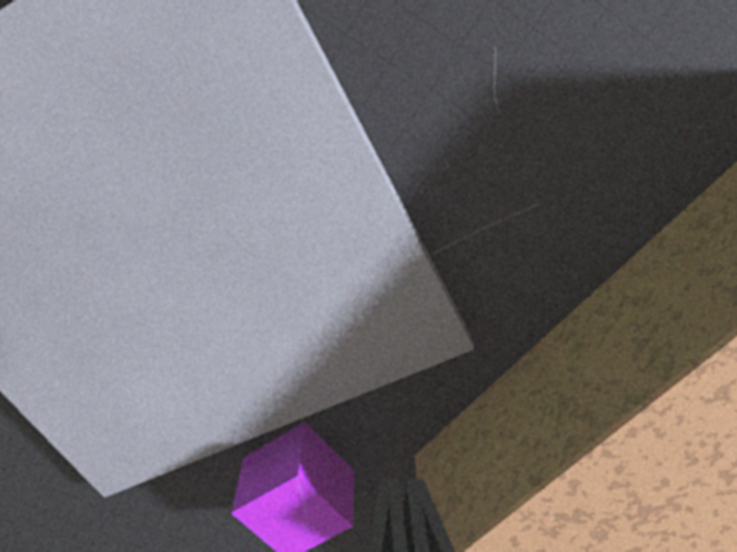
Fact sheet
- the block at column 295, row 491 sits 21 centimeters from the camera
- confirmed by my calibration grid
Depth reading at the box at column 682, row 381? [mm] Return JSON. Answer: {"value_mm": 158}
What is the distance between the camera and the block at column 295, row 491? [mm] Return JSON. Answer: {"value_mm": 210}
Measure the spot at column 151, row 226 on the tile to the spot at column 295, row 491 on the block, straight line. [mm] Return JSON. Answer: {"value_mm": 94}
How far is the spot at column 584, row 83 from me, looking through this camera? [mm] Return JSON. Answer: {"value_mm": 174}
